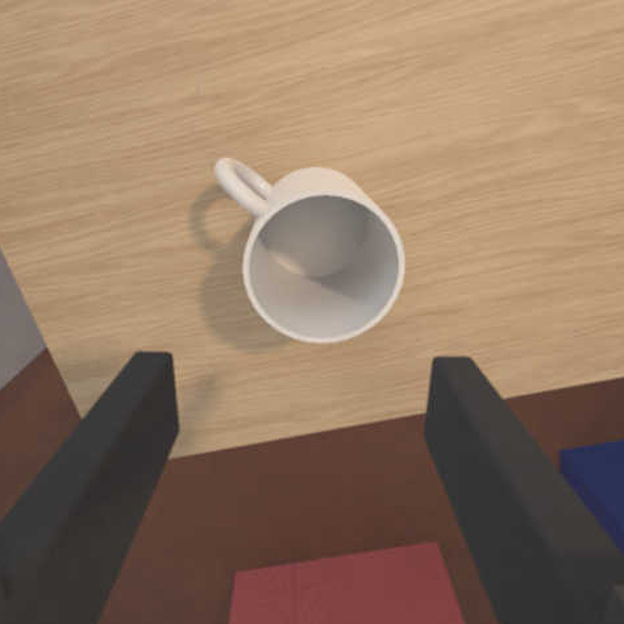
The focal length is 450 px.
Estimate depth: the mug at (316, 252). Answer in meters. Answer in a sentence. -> In camera coordinates, the mug at (316, 252) has a depth of 0.336 m.
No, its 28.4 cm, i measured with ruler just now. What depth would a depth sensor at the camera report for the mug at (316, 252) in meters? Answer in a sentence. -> The mug at (316, 252) sits 0.284 m from the camera.
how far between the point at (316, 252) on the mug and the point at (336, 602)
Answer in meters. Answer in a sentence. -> The Euclidean distance from the point at (316, 252) on the mug to the point at (336, 602) measures 1.202 m.
